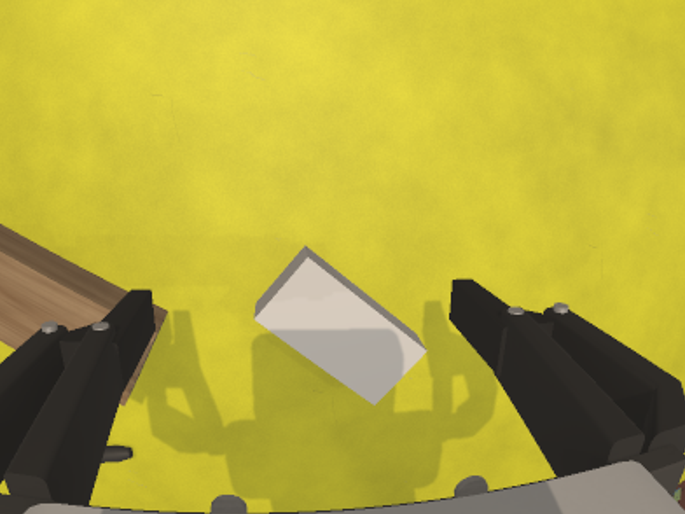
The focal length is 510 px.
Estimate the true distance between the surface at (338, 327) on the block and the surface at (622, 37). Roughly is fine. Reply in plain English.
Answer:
That's roughly 19 cm.
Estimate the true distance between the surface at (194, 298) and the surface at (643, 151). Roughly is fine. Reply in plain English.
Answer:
Close to 23 cm.
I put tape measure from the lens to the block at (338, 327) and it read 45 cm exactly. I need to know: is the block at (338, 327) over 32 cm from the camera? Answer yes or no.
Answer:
Yes.
